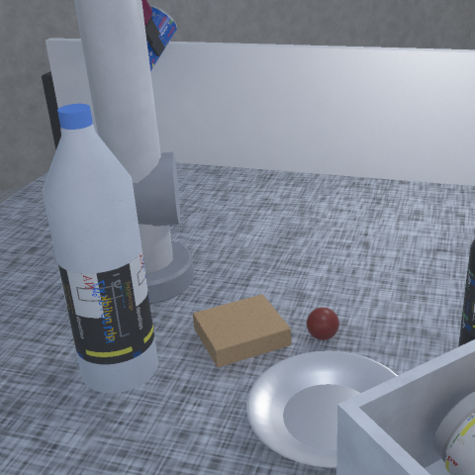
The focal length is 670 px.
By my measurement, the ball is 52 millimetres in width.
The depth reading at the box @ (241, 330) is 1100 millimetres.
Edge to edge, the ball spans 52 millimetres.
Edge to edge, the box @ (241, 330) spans 137 millimetres.
